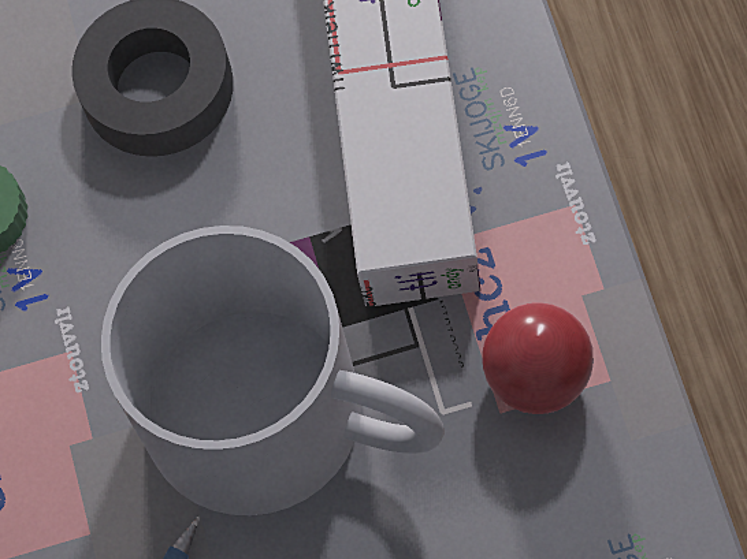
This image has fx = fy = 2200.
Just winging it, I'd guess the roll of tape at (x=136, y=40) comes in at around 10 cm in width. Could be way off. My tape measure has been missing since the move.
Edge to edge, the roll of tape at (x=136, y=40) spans 5.8 cm.
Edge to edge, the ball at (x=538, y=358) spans 3.9 cm.
